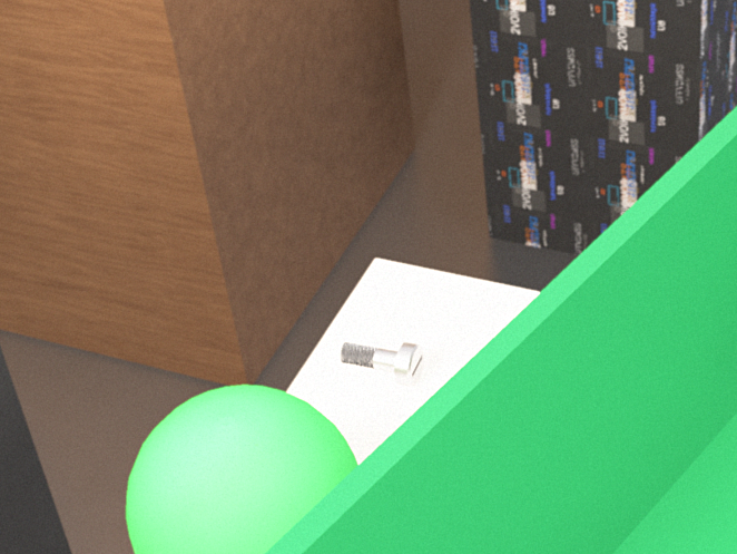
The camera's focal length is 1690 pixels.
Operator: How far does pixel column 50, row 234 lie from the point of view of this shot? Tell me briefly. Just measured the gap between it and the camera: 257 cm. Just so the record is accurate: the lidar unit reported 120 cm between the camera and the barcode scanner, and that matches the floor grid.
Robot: 257 cm, as you mentioned.
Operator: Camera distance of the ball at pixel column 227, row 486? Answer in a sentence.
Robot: That's 63 cm.
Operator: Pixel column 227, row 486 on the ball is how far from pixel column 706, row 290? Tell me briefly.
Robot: Straight line: 21 cm.
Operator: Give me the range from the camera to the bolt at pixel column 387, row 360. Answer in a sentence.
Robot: The camera is 79 cm from the bolt at pixel column 387, row 360.
